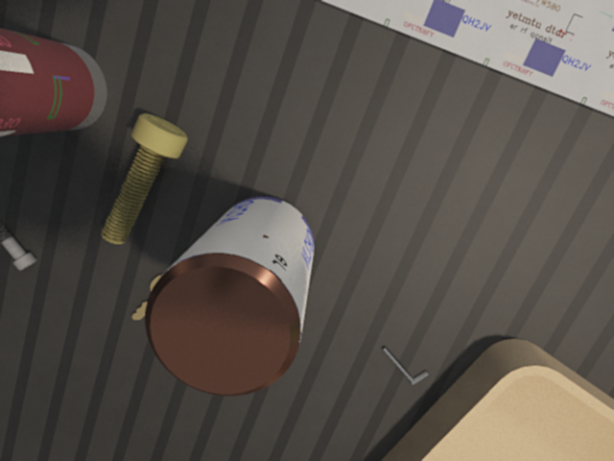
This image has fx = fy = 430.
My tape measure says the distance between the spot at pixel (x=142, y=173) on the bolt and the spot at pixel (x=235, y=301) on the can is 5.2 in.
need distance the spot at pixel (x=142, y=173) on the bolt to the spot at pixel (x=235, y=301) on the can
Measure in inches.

5.2 in

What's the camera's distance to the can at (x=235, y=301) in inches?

6.8 in

